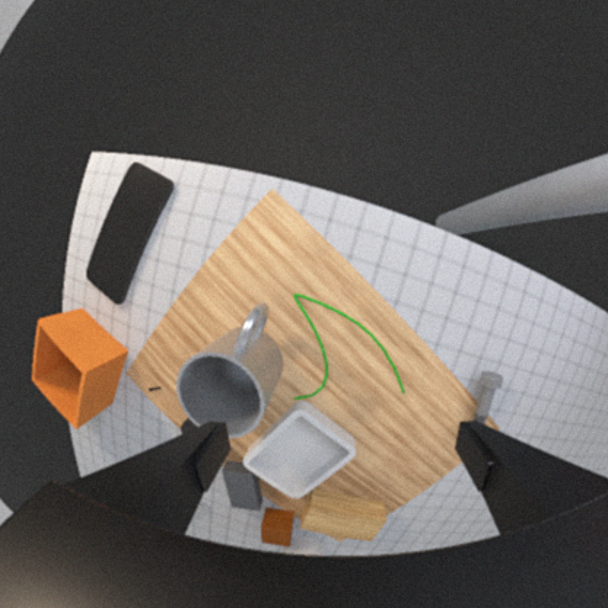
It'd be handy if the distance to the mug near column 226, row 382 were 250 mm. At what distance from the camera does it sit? Around 295 mm.
